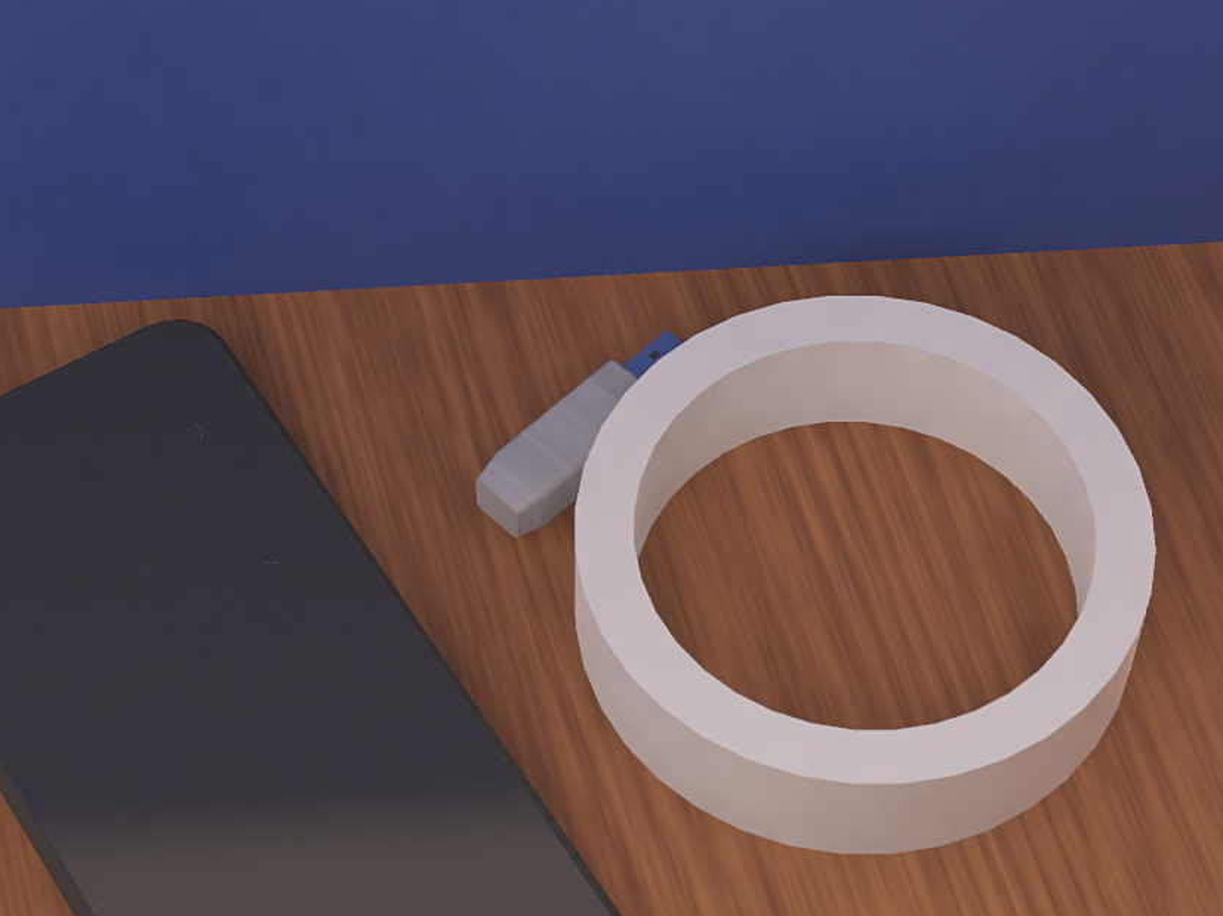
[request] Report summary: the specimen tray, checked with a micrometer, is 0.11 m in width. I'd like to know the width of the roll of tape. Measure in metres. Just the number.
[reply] 0.094
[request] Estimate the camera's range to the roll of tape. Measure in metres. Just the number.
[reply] 0.583
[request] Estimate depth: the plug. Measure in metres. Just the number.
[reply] 0.577
